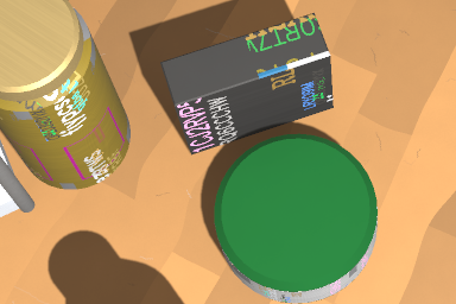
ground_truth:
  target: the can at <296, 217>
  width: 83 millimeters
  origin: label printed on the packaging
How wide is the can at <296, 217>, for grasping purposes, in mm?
83 millimeters
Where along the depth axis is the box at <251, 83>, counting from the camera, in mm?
718 millimeters
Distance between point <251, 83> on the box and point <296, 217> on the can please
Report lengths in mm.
74 millimeters
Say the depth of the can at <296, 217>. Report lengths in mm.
731 millimeters
